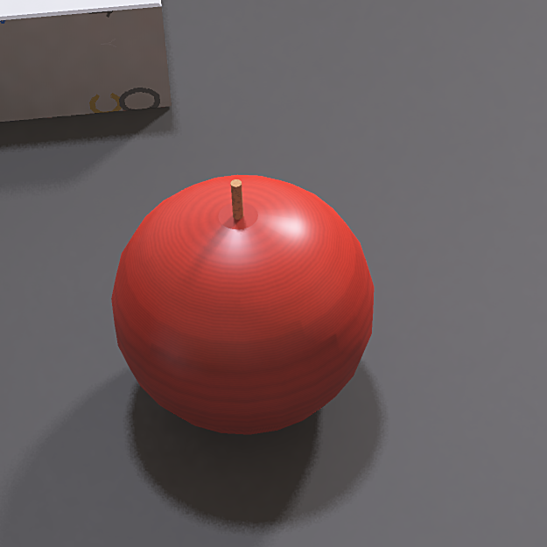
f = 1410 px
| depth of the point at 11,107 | 44.2 cm |
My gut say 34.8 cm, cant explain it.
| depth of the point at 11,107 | 44.2 cm |
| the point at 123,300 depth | 33.1 cm |
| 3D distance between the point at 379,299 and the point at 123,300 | 8.6 cm |
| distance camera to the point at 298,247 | 32.3 cm |
